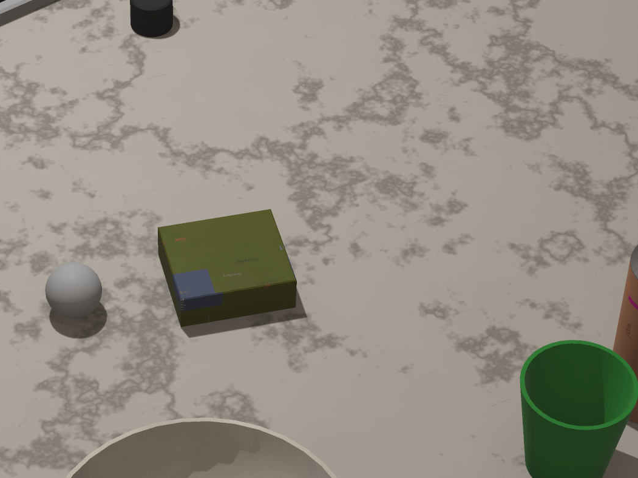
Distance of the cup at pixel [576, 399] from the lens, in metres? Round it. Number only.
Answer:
1.5
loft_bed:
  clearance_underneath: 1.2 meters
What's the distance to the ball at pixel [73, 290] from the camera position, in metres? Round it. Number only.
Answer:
1.6
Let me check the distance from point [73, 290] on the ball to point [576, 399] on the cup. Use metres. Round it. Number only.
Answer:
0.3
